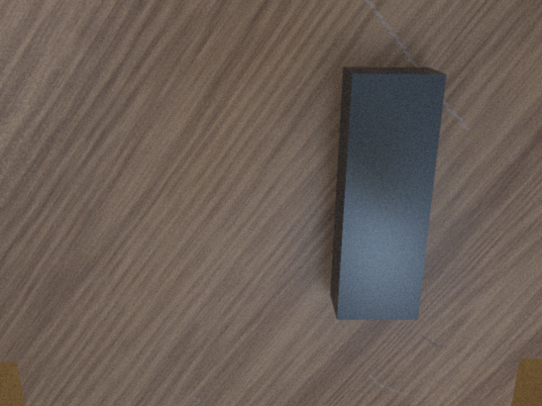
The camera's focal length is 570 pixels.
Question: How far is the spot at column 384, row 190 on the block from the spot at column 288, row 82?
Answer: Around 1.4 inches, point to point.

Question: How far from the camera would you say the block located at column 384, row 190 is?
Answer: Around 5.6 inches.

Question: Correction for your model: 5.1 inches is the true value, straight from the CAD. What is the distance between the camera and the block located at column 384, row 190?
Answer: You said it's 5.1 inches.

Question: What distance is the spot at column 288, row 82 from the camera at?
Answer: It's 5.2 inches away.

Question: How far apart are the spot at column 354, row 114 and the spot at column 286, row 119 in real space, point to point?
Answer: 0.7 inches

